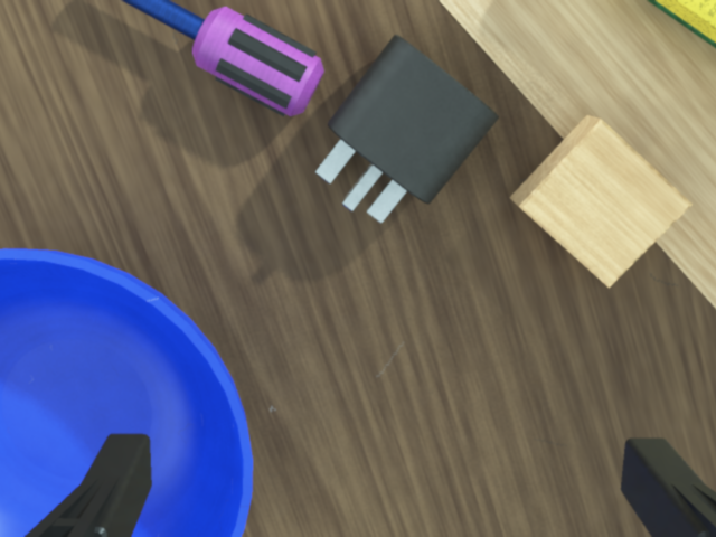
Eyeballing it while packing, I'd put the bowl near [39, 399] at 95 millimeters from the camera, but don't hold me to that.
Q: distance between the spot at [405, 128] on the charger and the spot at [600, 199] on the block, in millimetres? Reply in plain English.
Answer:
They're about 69 millimeters apart.
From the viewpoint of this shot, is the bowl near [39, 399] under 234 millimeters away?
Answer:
No
